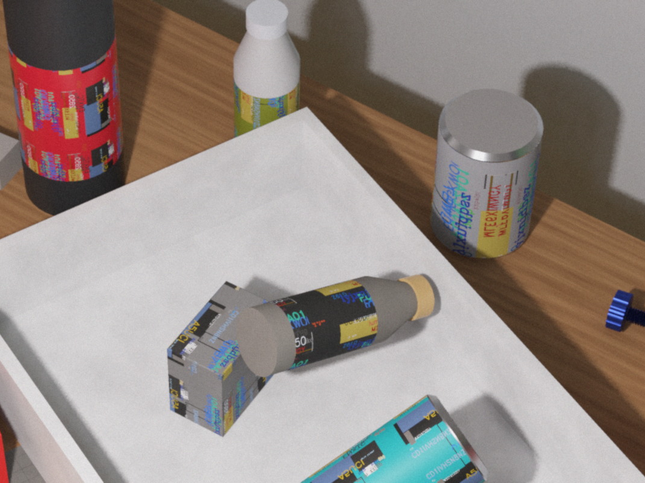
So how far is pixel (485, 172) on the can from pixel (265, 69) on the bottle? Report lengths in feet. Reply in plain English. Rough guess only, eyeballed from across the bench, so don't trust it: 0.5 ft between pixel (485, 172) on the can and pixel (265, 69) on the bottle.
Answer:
It's about 0.6 ft.
